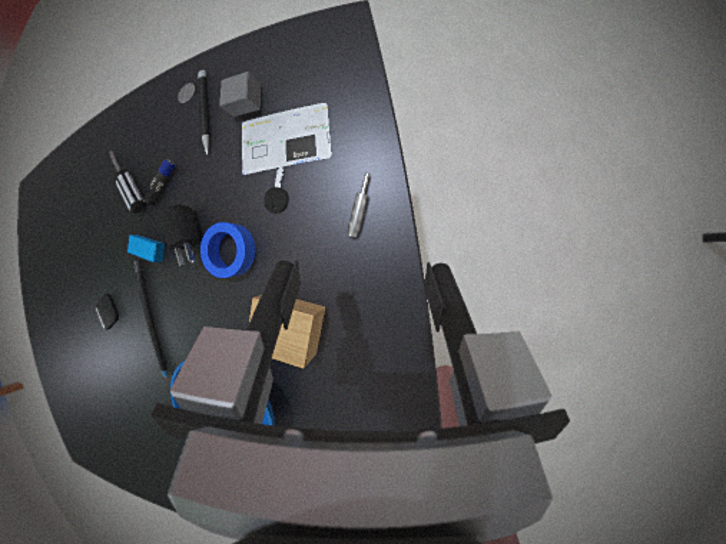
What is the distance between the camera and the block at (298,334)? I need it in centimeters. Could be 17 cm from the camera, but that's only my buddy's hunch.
Approx. 22.5 cm
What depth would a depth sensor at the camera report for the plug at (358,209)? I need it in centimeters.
Approx. 23.7 cm
